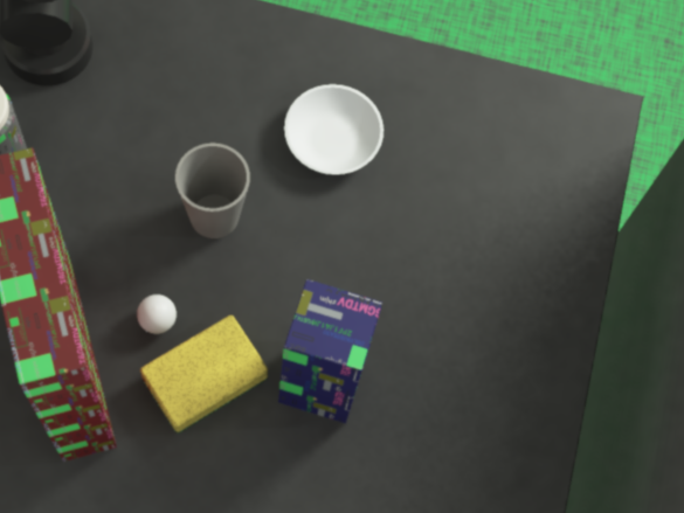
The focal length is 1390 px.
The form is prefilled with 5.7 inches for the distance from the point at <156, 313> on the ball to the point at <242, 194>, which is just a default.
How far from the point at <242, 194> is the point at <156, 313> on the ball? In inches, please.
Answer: 6 inches.
